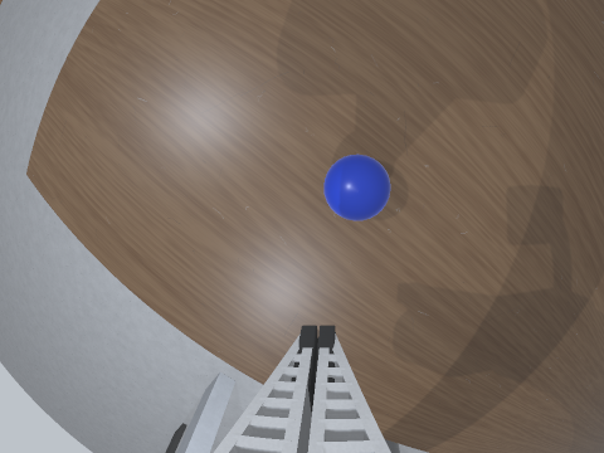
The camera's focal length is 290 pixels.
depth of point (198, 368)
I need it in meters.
About 1.405 meters
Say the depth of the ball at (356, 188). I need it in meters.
About 0.148 meters
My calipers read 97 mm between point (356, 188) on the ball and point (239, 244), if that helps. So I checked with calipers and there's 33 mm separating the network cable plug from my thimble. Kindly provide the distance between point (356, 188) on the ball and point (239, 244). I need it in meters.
0.097 meters
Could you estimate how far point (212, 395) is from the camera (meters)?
About 1.179 meters
